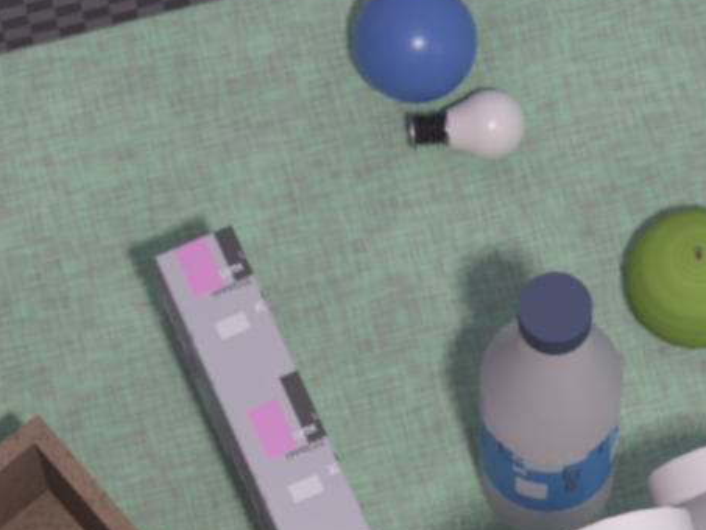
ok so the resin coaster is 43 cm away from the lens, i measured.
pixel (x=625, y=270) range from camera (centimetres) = 213
